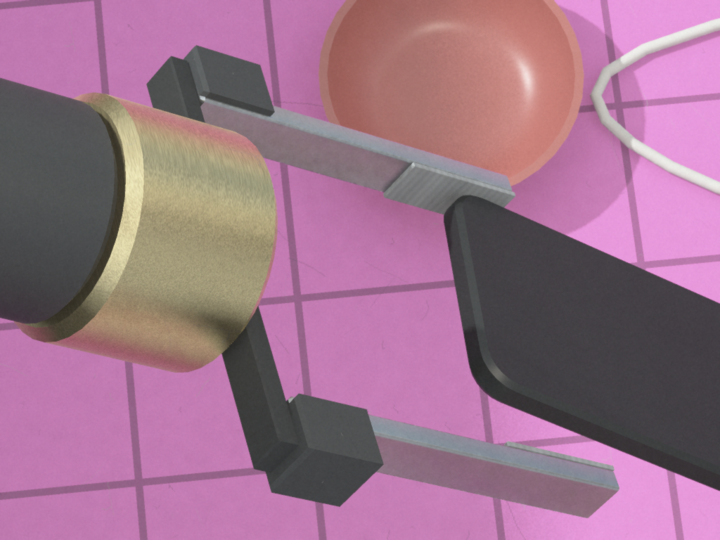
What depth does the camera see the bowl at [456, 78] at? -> Approx. 110.3 cm.
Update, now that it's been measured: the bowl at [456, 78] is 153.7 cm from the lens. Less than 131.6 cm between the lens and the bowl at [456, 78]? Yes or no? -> No.
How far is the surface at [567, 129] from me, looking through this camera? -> Approx. 150.1 cm.
